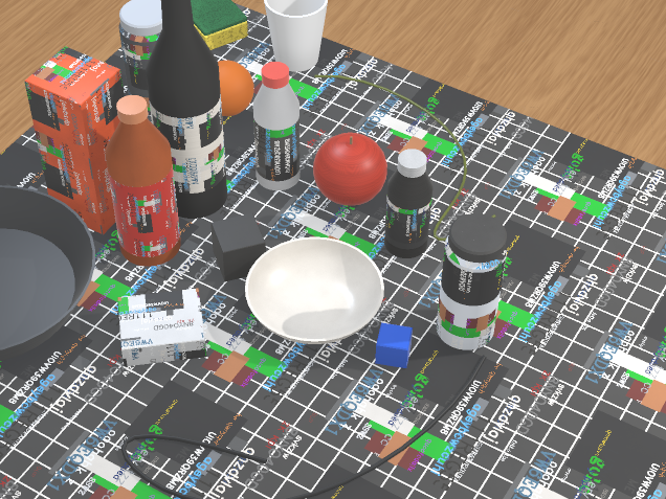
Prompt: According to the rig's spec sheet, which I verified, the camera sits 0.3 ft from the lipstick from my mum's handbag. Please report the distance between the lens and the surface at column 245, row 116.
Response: 5.3 ft

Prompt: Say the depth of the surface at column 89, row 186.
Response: 4.7 ft

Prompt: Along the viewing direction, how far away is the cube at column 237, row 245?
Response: 4.6 ft

